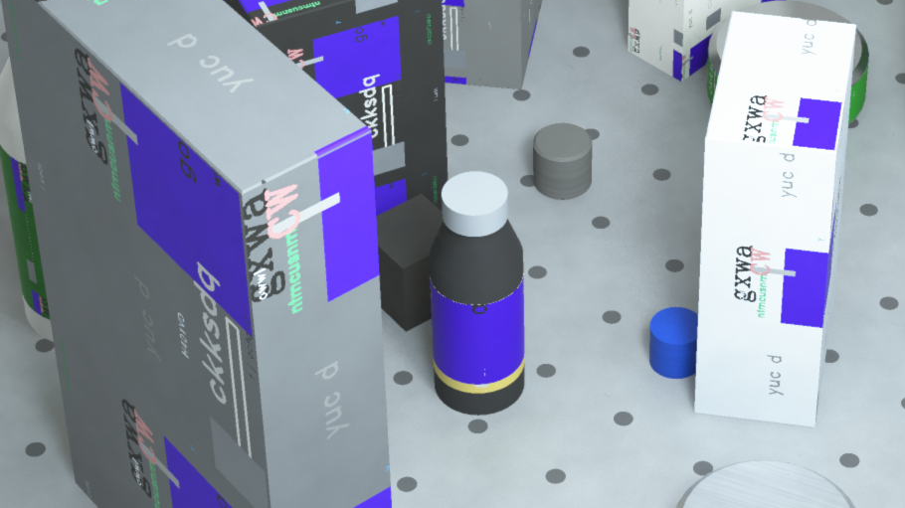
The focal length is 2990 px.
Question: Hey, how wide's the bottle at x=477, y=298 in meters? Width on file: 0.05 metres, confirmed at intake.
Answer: 0.05

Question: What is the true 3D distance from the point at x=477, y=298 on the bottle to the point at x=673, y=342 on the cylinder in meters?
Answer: 0.13

